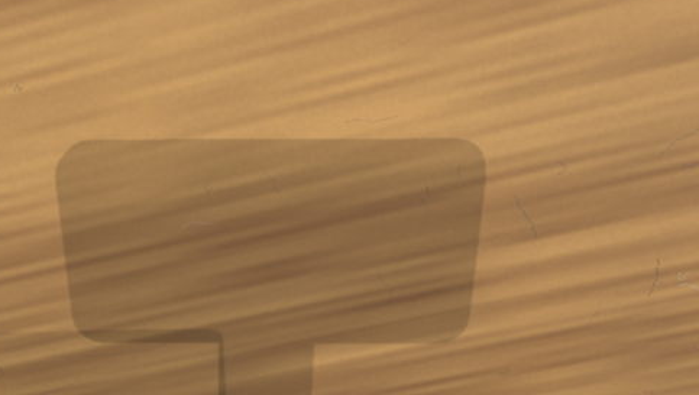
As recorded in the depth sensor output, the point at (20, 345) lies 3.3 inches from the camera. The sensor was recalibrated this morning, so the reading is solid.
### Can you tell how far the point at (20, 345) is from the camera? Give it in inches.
3.3 inches, going by the figure you gave.

